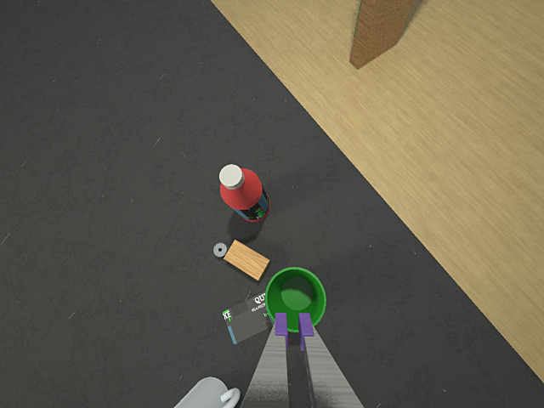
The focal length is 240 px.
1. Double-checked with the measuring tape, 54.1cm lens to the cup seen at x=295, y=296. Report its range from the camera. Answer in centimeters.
54.1cm
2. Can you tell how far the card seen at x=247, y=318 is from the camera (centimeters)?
54.6cm
